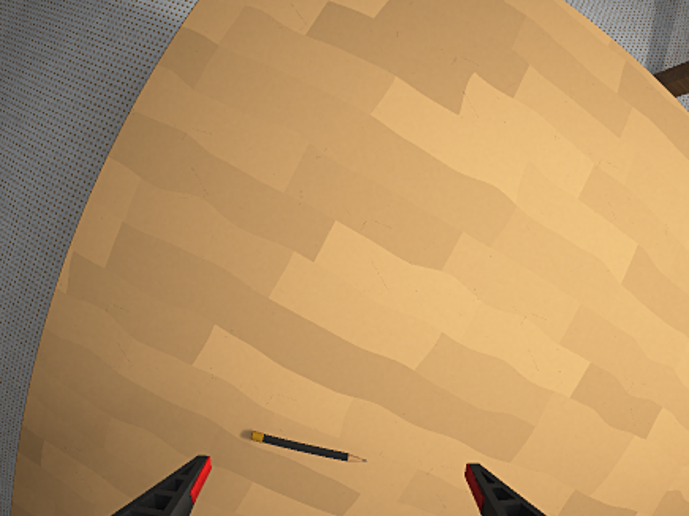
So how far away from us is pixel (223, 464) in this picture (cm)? 36.2 cm
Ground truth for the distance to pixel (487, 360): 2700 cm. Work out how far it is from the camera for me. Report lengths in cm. That 2700 cm doesn't fit this picture. I'd estimate 36.8 cm.
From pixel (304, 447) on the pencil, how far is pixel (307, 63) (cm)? 34.1 cm
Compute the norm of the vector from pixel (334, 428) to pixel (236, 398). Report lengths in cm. 9.4 cm
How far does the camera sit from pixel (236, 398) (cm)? 35.8 cm
